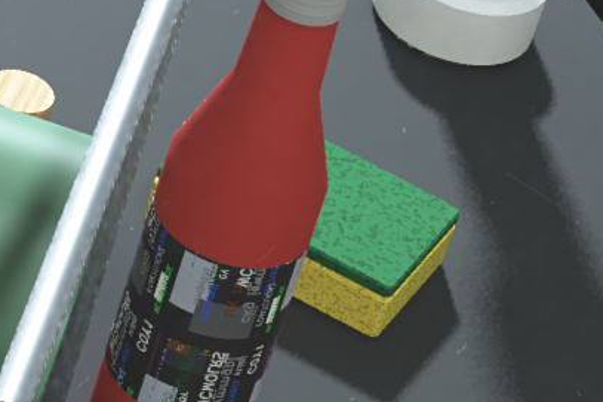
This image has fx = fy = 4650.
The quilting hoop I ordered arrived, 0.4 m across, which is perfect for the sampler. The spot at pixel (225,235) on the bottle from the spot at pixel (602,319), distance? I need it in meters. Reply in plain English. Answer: I'd say 0.28 m.
